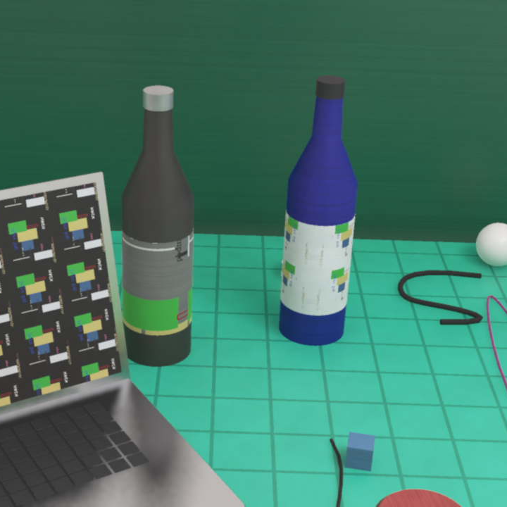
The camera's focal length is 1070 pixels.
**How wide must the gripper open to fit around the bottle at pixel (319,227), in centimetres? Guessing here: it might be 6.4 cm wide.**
Measured across, the bottle at pixel (319,227) comes to 7.3 cm.

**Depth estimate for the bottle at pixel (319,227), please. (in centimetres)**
The bottle at pixel (319,227) has a depth from the camera of 114.6 cm.

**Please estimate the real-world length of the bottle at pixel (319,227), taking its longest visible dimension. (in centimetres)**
The true length of the bottle at pixel (319,227), not its pixel size, is 30.7 cm.

